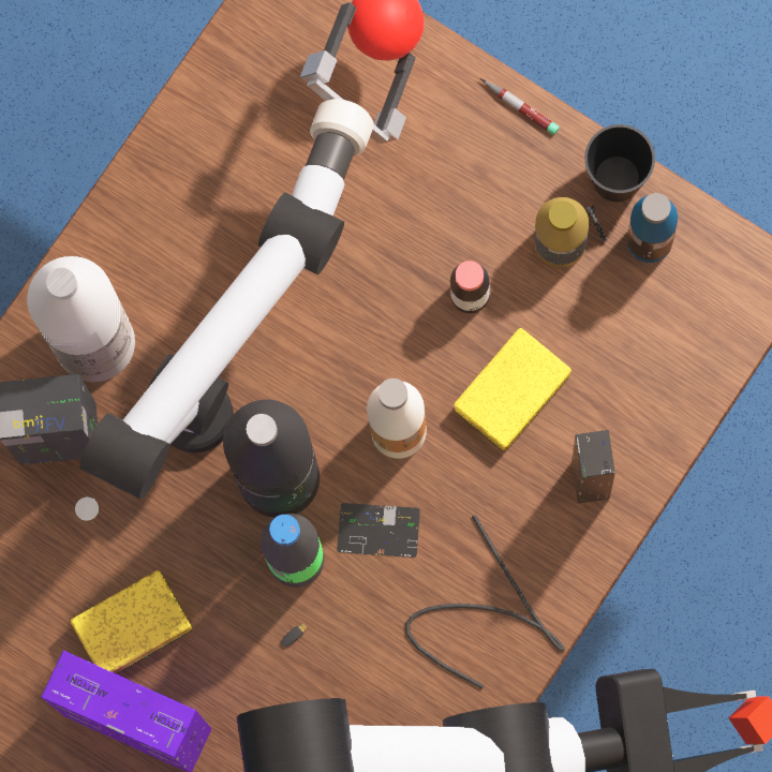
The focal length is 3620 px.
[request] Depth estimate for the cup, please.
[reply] 3.97 metres, roughly.
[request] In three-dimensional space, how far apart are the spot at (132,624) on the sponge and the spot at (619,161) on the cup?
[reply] roughly 0.73 metres
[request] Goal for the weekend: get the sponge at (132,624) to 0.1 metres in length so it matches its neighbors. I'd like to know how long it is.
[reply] I make the sponge at (132,624) about 0.11 metres.
